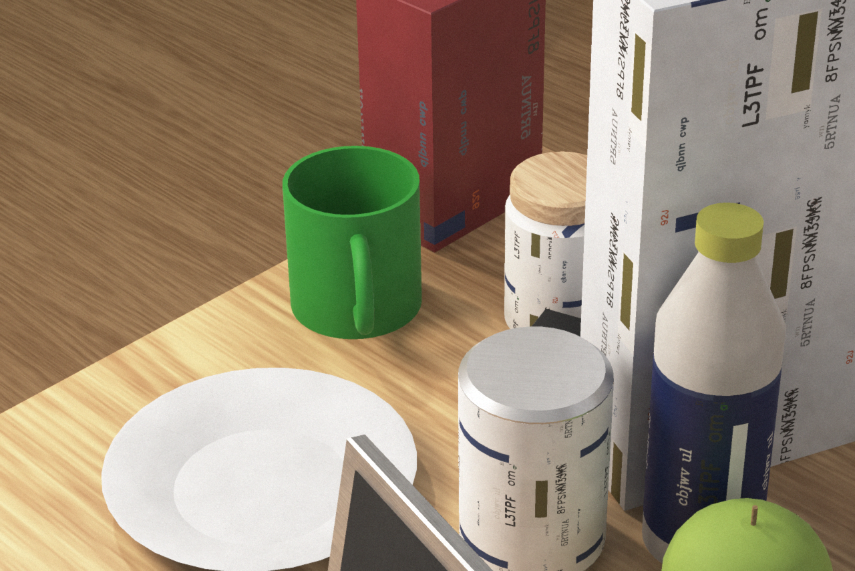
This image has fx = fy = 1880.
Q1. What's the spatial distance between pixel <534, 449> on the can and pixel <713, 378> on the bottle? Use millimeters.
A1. 89

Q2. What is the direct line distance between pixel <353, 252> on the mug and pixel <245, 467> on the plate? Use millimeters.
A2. 135

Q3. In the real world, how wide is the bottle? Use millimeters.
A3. 59

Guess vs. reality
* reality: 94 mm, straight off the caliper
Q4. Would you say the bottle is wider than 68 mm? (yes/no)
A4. yes

